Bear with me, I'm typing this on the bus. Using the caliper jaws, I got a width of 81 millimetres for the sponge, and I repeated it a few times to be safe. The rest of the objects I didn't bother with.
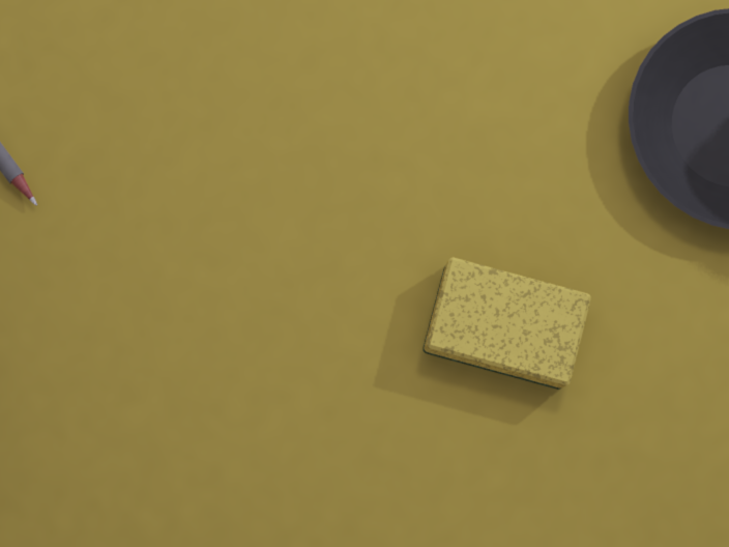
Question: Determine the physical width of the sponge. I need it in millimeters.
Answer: 81 millimetres

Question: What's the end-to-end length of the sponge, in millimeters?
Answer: 121 millimetres

